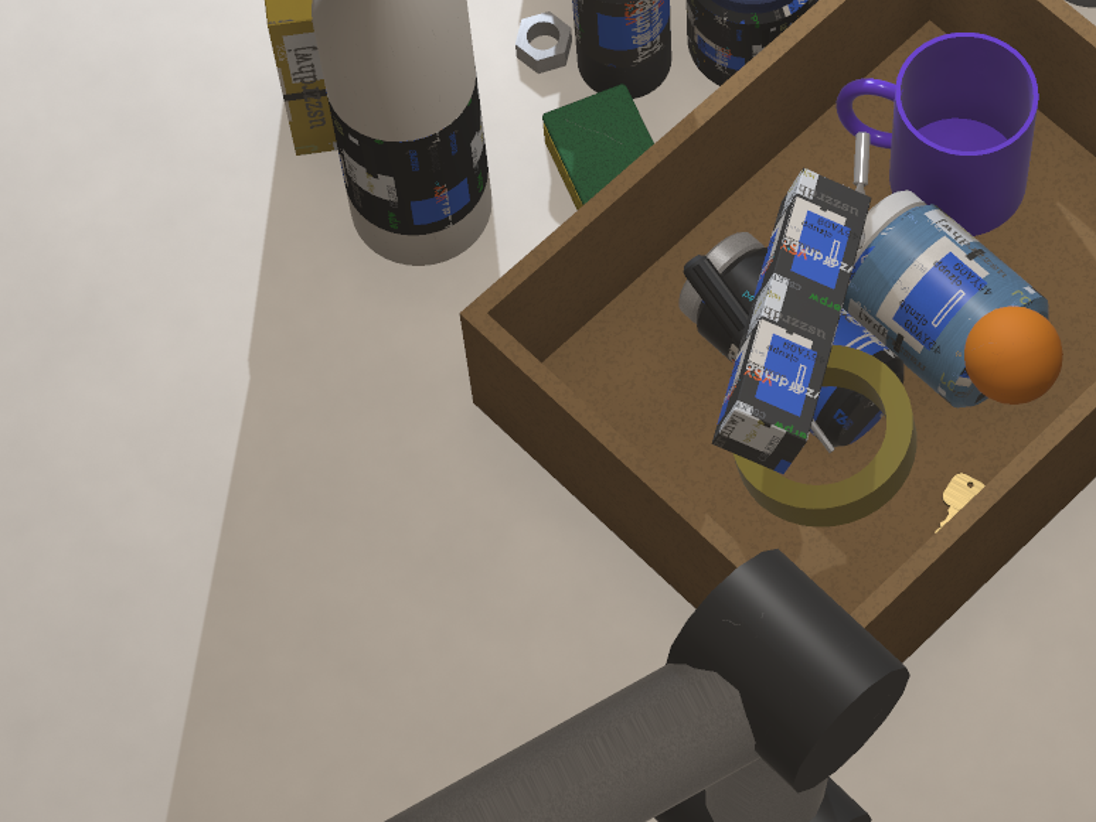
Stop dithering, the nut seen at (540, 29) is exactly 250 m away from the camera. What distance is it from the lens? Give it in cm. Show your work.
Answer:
250 m can't be right, so I'll go by the picture.
Actual size ≈ 3.5 cm
Endpoints: (516, 42), (571, 42)
Apparent size = 571 - 516 = 55 px
Focal length ≈ 3690 px
Depth = focal length × actual size / apparent size = 3690 × 3.5 / 55 = 234.8 cm
